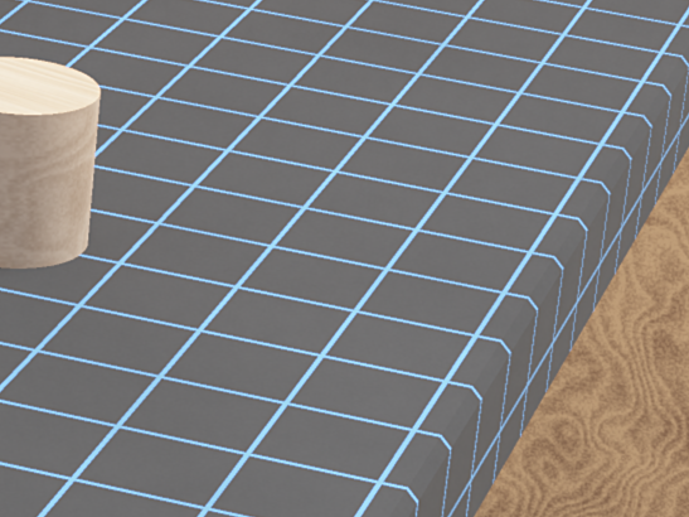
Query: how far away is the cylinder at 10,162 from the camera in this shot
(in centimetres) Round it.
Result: 65
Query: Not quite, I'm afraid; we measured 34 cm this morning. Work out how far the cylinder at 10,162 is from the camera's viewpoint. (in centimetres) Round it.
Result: 34
